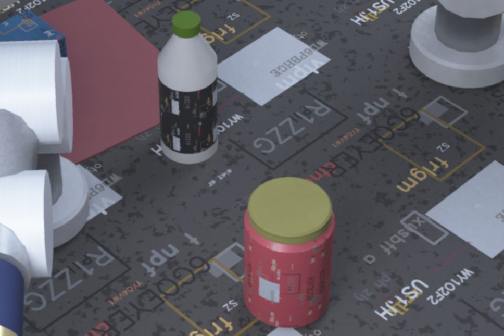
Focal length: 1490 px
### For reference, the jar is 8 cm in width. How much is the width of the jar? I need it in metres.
0.08 metres

